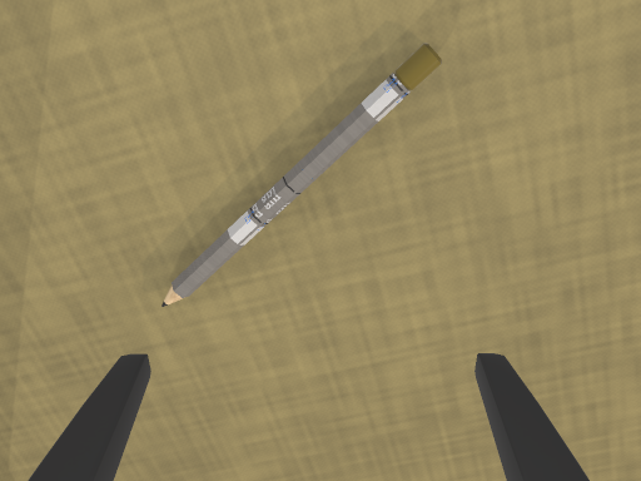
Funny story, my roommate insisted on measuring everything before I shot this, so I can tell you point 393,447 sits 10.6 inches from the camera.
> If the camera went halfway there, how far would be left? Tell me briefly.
That comes to 5.3 inches.
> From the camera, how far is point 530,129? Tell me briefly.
Point 530,129 is at a depth of 7.9 inches.
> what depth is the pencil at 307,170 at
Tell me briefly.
The pencil at 307,170 has a depth from the camera of 7.8 inches.
